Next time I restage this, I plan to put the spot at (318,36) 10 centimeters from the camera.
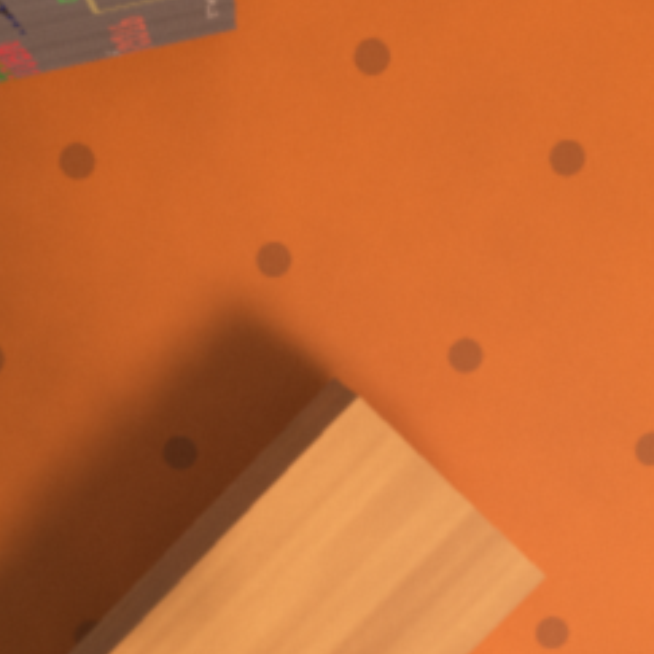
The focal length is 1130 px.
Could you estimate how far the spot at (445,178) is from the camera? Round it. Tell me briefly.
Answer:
Roughly 23 centimeters.
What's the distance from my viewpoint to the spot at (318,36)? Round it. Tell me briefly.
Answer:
It's roughly 23 centimeters from the lens.
